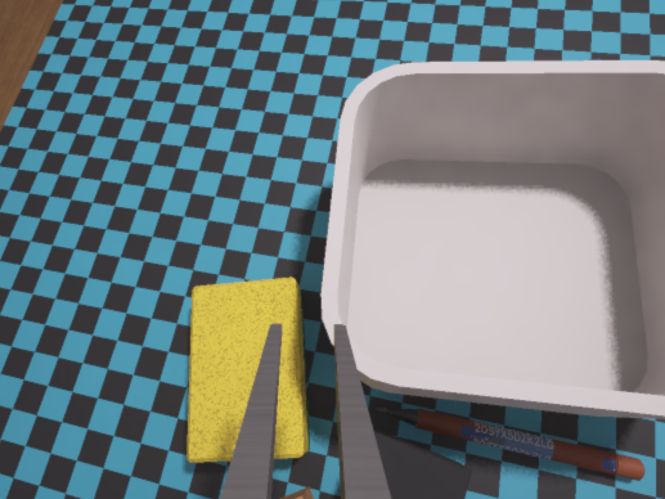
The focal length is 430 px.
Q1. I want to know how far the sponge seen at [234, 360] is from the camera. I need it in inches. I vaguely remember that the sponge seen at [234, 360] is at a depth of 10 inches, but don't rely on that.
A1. Around 8.8 inches.

